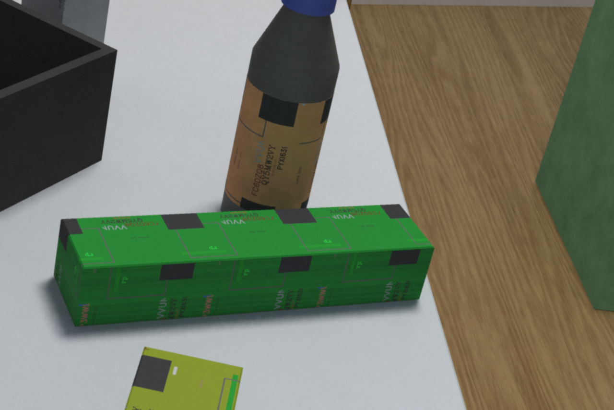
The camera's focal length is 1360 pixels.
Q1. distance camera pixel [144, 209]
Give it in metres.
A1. approximately 0.793 metres

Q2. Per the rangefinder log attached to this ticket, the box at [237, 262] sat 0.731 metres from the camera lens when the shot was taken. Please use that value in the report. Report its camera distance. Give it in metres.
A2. 0.731 metres

